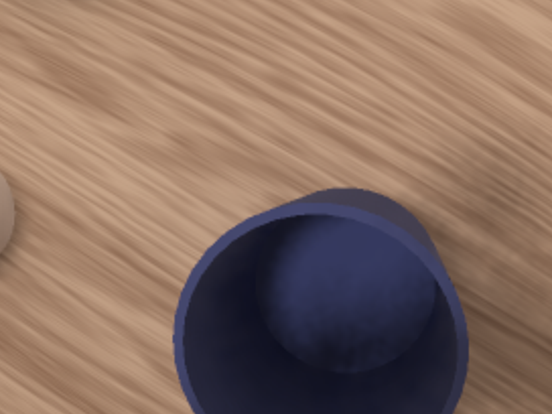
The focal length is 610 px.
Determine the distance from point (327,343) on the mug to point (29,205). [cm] 15.5 cm
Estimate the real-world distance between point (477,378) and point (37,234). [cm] 21.3 cm
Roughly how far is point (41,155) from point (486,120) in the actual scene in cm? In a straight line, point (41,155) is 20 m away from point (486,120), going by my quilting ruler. 20 m can't be right. It looks like about 19.8 cm.
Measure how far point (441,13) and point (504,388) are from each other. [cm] 16.1 cm
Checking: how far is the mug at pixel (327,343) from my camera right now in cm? 24.9 cm
